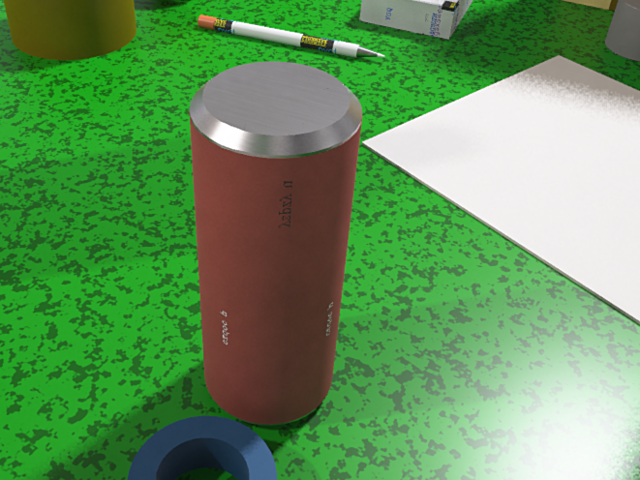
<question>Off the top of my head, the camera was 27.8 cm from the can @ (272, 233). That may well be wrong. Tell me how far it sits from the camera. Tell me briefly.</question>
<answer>Somewhere near 22.5 cm.</answer>
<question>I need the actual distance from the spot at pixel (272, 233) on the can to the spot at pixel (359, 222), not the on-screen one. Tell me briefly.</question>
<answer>About 17.3 cm apart.</answer>
